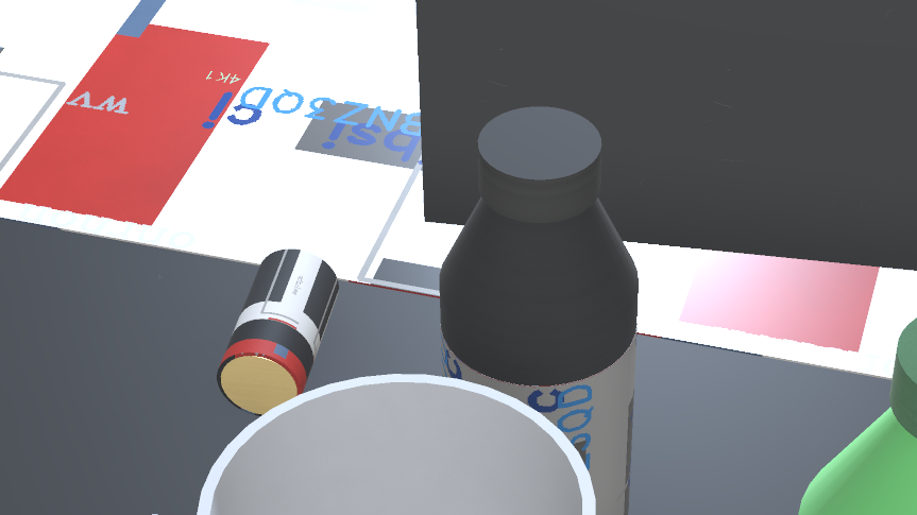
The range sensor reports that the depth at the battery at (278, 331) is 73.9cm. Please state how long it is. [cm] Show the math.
Distance ≈ 73.9 cm (your figure)
Edges: (247, 412), (311, 254)
Span in pixels = sqrt((311 - 247)^2 + (412 - 254)^2) = 170 px
Focal length ≈ 2190 px
Physical span = distance * span in pixels / focal length = 73.9 * 170 / 2190 = 5.7 cm
